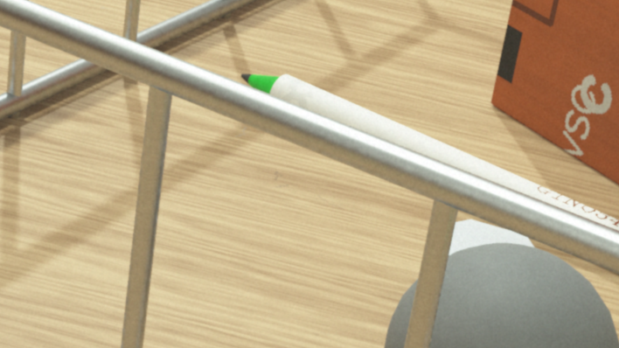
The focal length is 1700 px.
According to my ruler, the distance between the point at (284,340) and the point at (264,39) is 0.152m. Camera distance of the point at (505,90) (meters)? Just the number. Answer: 0.454
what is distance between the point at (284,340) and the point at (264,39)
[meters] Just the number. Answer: 0.152
